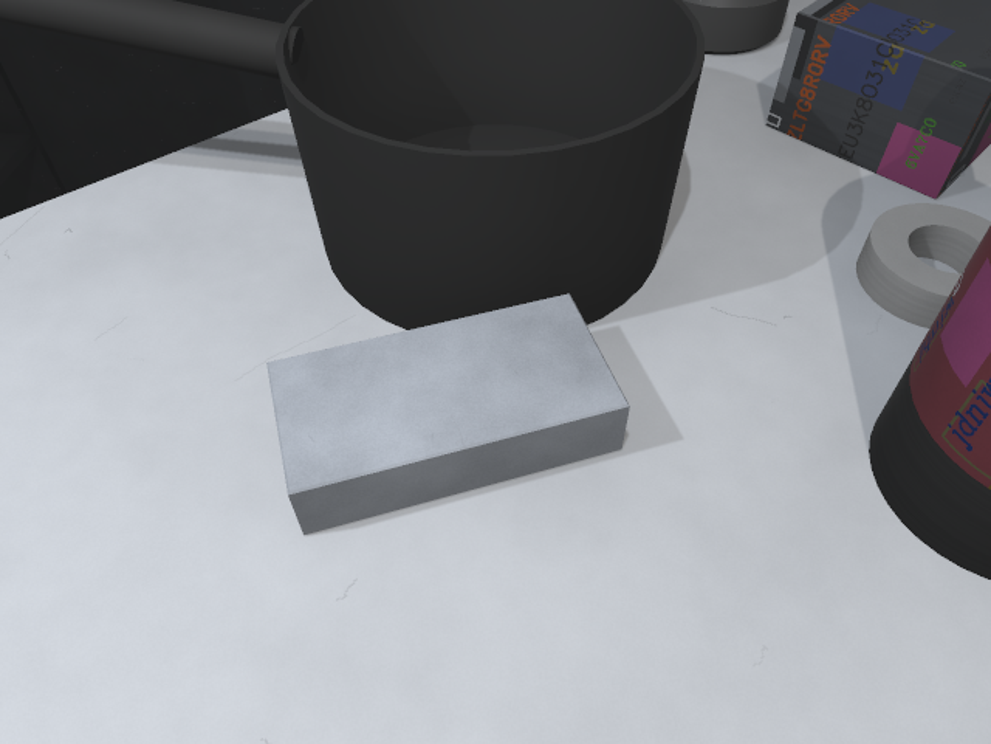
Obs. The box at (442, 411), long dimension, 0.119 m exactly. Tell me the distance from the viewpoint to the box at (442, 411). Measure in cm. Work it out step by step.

Real size ≈ 11.9 cm (your figure)
Endpoints: (280, 450), (609, 367)
Size in pixels = √((609 − 280)² + (450 − 367)²) = 339 px
Focal length ≈ 790 px
Distance from the camera = focal length × real size ÷ size in pixels = 790 × 11.9 ÷ 339 = 27.7 cm
